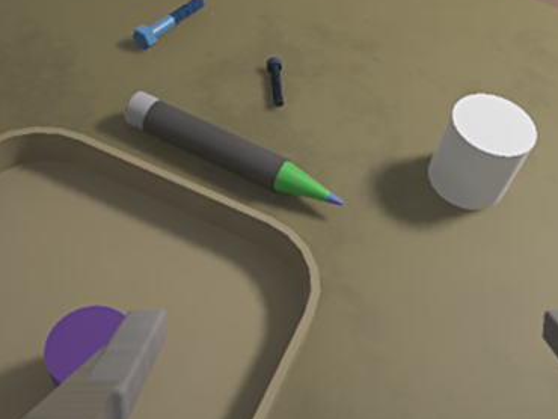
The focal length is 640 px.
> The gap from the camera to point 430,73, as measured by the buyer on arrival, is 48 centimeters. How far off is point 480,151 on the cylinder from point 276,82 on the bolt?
15.2 centimeters.
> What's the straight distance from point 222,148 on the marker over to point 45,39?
17 centimeters.
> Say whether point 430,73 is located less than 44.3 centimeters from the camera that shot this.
Nope.
